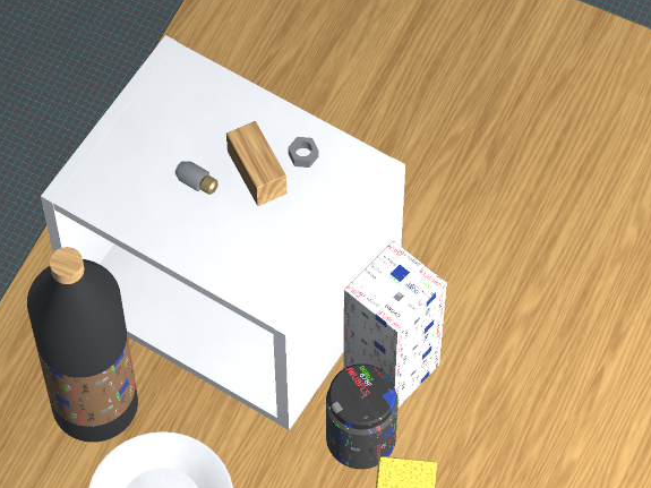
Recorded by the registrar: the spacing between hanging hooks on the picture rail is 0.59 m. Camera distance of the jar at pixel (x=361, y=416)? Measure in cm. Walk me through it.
True size: about 6.8 cm
Edges: (326, 416), (396, 416)
Apparent size = 396 - 326 = 70 px
Focal length: about 2500 px
Distance = focal length * true size / apparent size = 2500 * 6.8 / 70 = 242.9 cm
